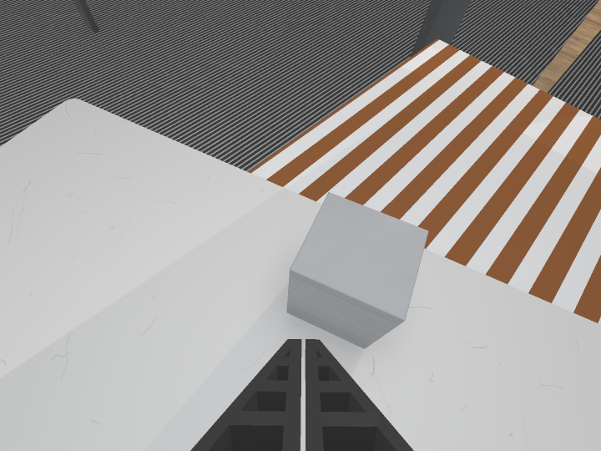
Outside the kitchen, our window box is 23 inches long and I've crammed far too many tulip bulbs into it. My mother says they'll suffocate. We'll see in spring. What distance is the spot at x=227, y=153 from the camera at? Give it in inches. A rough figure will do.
59 inches
